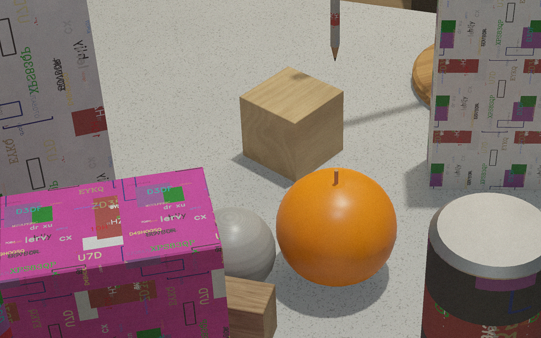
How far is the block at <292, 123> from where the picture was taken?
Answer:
733 mm
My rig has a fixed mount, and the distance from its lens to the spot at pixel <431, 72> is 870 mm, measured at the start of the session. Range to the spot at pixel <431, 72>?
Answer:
870 mm
